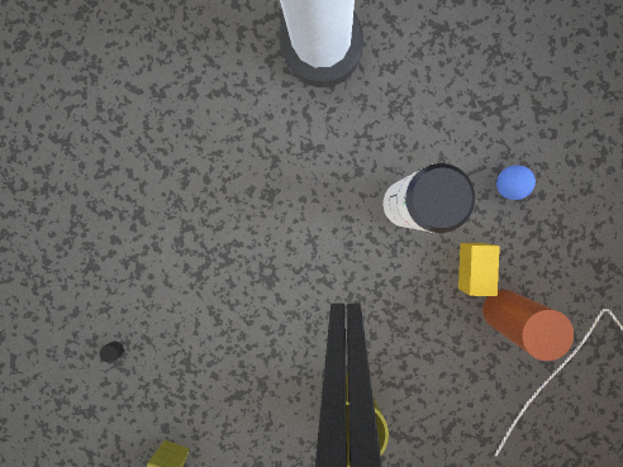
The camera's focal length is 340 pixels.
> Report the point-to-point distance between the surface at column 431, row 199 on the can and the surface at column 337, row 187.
The segment joining the surface at column 431, row 199 on the can and the surface at column 337, row 187 has a length of 15.2 cm.
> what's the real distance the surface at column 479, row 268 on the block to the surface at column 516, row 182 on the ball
The segment joining the surface at column 479, row 268 on the block and the surface at column 516, row 182 on the ball has a length of 9.7 cm.
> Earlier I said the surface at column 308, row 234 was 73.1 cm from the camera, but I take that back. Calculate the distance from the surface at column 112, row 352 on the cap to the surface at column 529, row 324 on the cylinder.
The straight-line distance between the surface at column 112, row 352 on the cap and the surface at column 529, row 324 on the cylinder is 43.6 cm.
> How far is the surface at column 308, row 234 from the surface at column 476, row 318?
A string stretched from the surface at column 308, row 234 to the surface at column 476, row 318 would measure 21.9 cm.
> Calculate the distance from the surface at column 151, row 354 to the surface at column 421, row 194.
Measured in 3D, the distance from the surface at column 151, row 354 to the surface at column 421, row 194 is 35.4 cm.
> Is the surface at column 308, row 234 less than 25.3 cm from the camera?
No.
